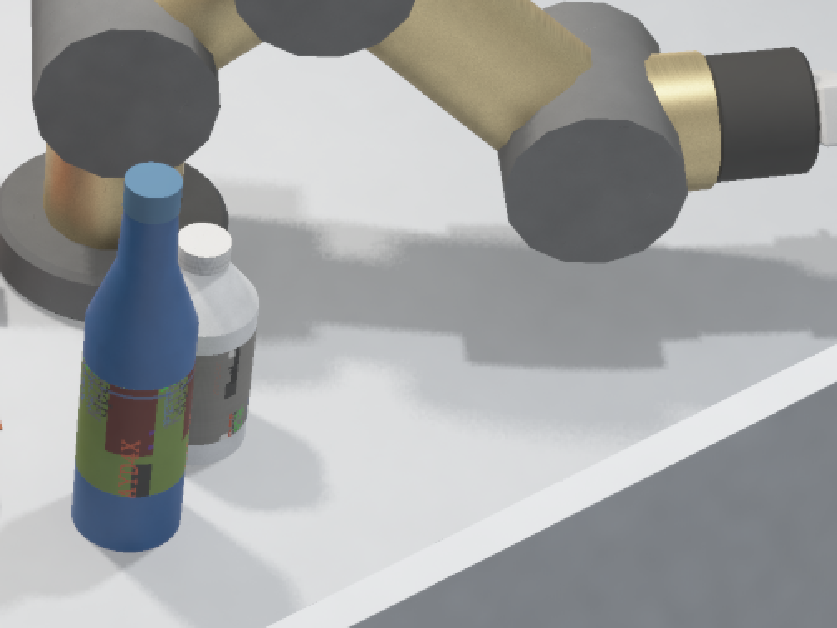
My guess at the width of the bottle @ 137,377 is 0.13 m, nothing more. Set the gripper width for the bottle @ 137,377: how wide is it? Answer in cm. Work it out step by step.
Depth ≈ 213.9 cm
Opposite edges: (84, 352), (194, 361)
Size in pixels = √((194 - 84)² + (361 - 352)²) = 110 px
Focal length ≈ 4080 px
Physical size = depth · size in pixels / focal length = 213.9 · 110 / 4080 = 5.8 cm
